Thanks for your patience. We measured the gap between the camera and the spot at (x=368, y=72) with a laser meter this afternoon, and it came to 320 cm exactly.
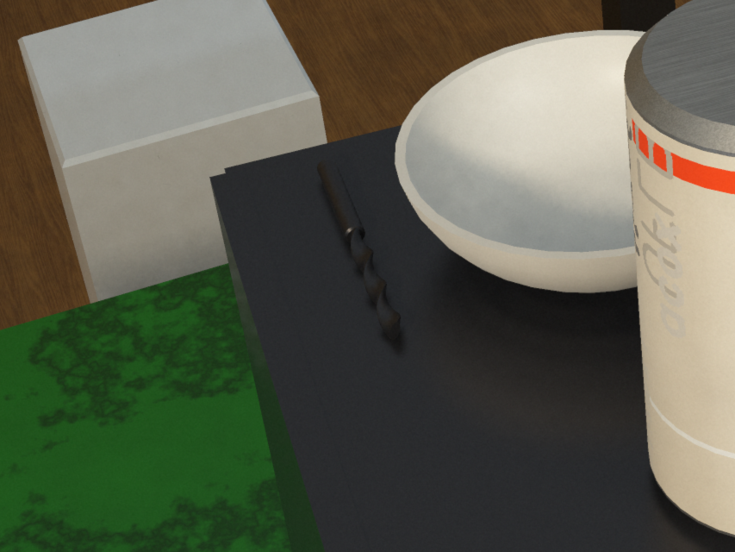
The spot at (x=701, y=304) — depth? 51.8 cm
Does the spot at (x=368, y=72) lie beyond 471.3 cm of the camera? no
